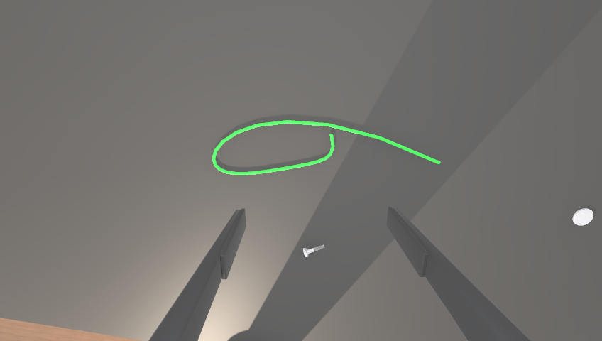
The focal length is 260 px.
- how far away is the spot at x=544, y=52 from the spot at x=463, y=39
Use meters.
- 0.074 m
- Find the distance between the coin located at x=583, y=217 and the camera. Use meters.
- 0.276 m
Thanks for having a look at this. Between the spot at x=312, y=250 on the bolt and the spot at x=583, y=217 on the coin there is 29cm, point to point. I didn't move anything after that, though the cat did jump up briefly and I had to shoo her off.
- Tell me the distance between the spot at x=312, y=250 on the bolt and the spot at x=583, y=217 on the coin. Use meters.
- 0.29 m
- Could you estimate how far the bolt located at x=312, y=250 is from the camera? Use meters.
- 0.281 m
